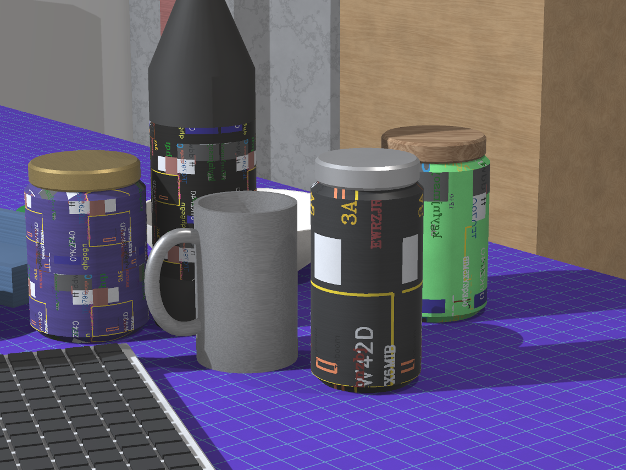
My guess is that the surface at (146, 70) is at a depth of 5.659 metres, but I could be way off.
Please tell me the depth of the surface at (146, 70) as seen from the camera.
5.08 metres

